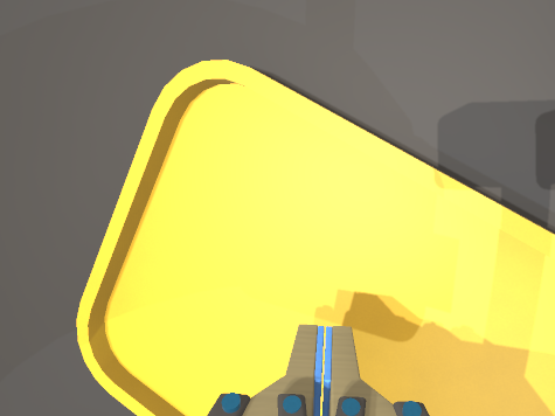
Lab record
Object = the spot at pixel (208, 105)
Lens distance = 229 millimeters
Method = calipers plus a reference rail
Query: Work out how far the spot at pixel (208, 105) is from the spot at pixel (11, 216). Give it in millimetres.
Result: roughly 184 millimeters
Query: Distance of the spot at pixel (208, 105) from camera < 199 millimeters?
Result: no
